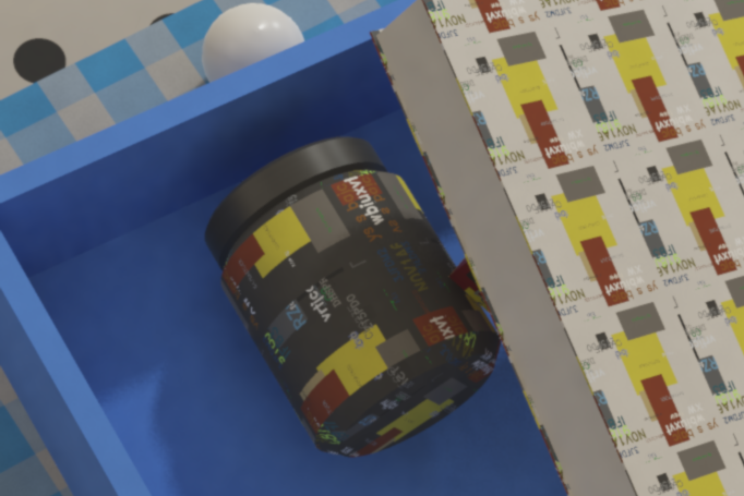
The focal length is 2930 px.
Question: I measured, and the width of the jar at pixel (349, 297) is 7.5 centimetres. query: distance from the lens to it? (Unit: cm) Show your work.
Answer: Actual size = 7.5 cm (as stated)
Opposite edges: (258, 349), (440, 240)
Apparent size = √((440 − 258)² + (349 − 240)²) = 212 px
Depth = focal length × actual size / apparent size = 2930 × 7.5 / 212 = 103.7 cm
